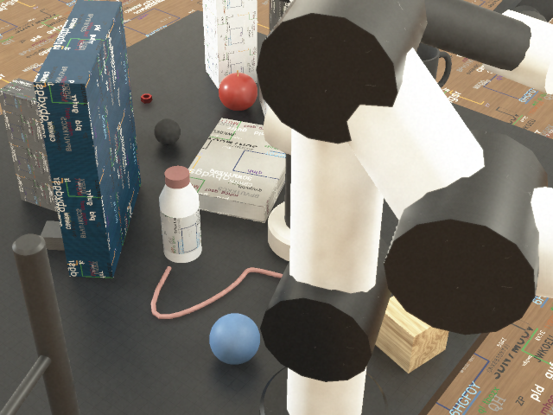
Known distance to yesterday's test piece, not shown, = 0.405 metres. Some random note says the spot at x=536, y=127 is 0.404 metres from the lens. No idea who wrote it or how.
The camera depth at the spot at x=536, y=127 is 2.534 metres.
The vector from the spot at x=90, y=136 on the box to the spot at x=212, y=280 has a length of 0.249 metres.
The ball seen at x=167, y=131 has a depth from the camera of 1.292 metres.
